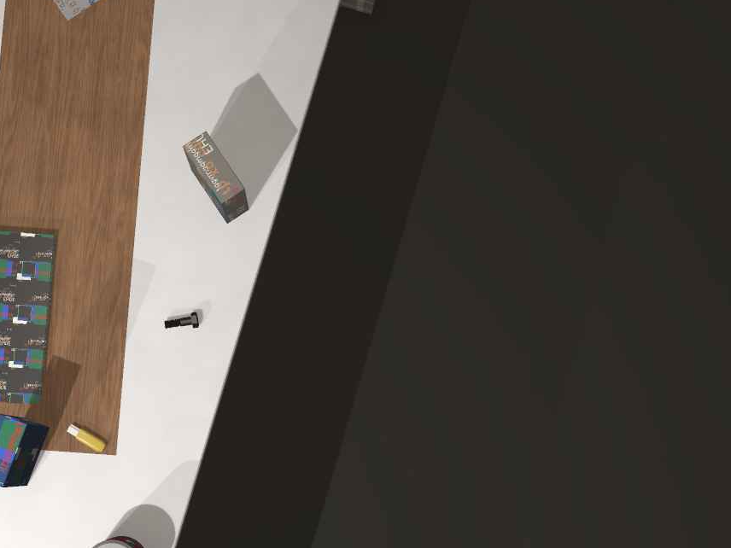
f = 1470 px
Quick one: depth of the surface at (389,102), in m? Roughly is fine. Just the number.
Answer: 3
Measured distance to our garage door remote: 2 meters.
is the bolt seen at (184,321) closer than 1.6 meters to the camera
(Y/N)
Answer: N.
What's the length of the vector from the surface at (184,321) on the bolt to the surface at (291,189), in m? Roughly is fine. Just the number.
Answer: 1
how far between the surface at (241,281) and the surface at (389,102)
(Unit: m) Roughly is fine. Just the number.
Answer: 1.1
